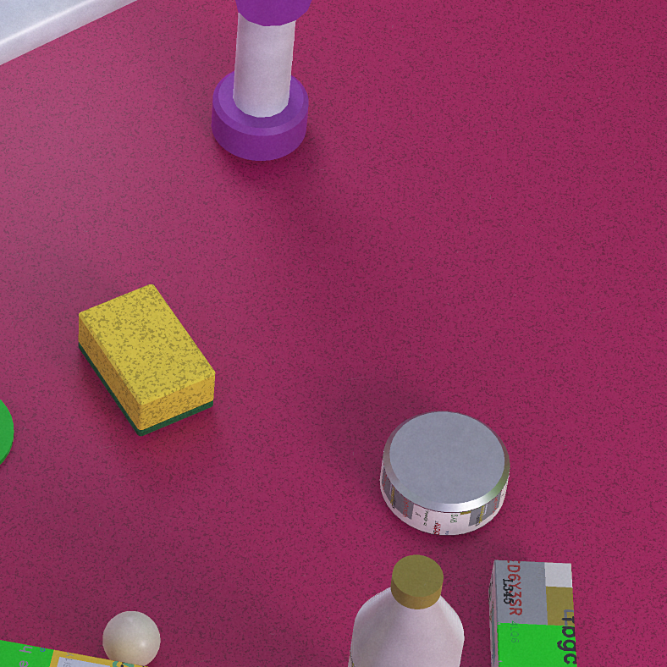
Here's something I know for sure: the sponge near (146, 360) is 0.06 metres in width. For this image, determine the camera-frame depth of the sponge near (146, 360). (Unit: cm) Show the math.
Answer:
Actual span ≈ 6.0 cm (your figure)
Opposite edges: (105, 387), (186, 332)
Span in the image = √((186 - 105)² + (387 - 332)²) = 98 px
Focal length ≈ 3190 px
Distance = focal length · actual span / span in the image = 3190 · 6.0 / 98 = 195.3 cm
